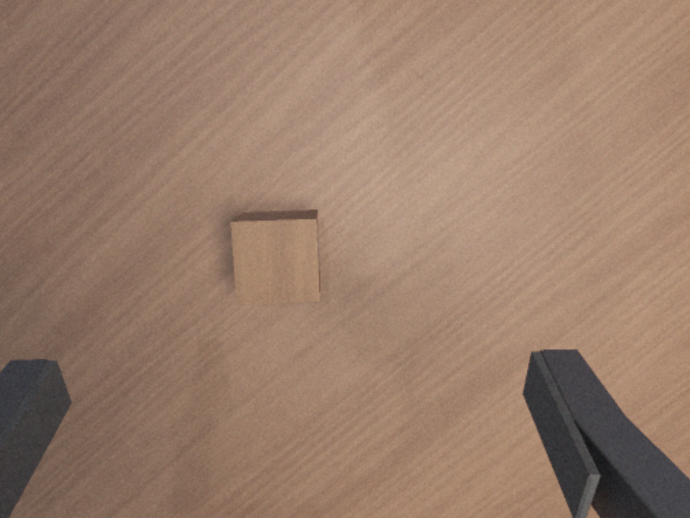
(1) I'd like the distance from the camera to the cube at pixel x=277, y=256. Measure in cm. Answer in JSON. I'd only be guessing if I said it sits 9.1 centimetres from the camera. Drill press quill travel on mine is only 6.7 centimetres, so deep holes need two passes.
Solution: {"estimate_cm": 21.2}
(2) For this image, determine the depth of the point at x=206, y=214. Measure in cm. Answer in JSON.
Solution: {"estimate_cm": 24}
